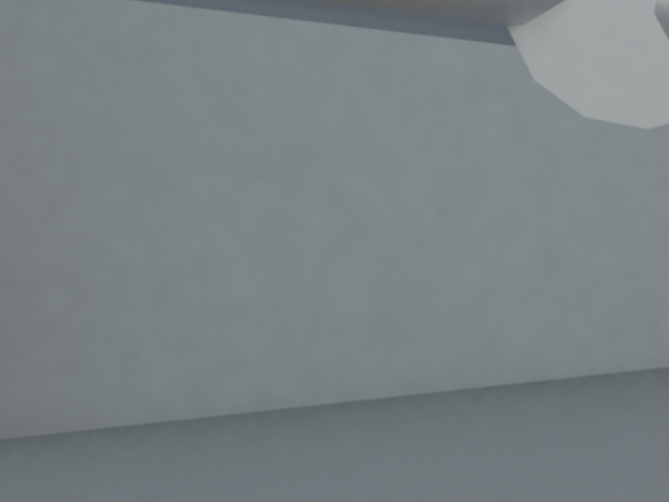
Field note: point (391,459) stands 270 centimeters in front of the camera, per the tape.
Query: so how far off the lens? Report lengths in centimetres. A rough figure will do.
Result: 270 centimeters
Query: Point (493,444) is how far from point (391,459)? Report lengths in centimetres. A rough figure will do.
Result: 15 centimeters
